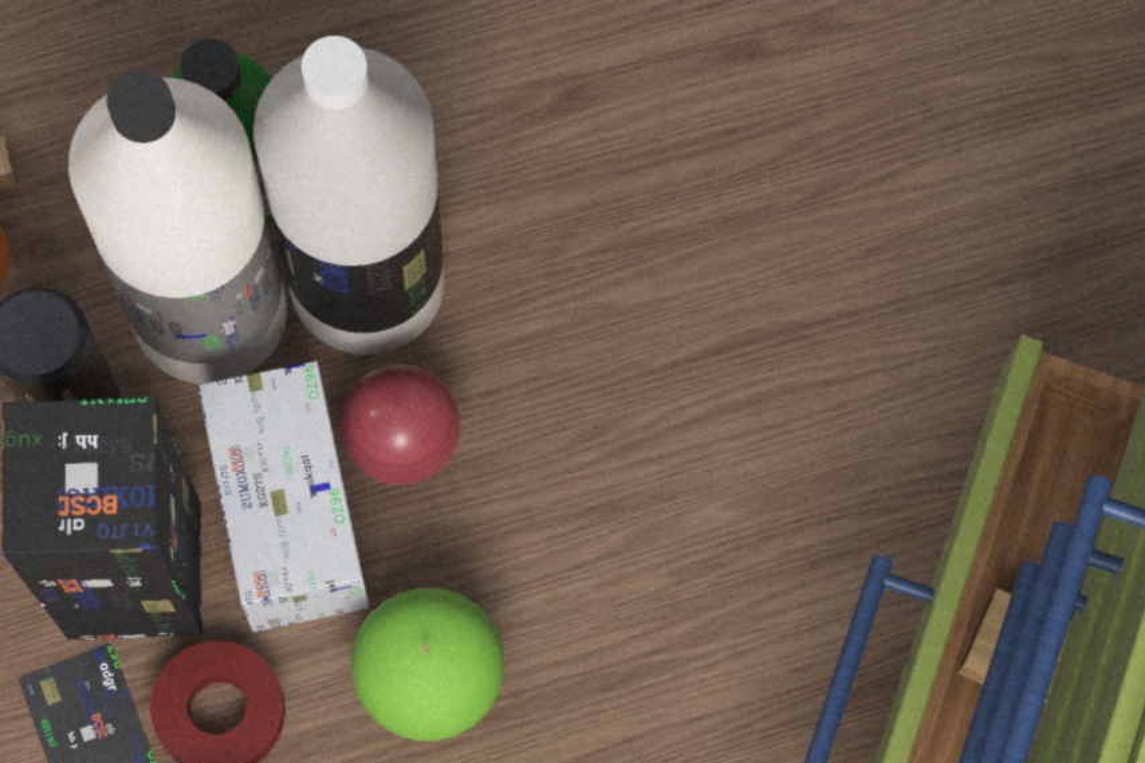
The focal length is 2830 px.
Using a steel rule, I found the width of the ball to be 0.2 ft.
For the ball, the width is 0.2 ft.
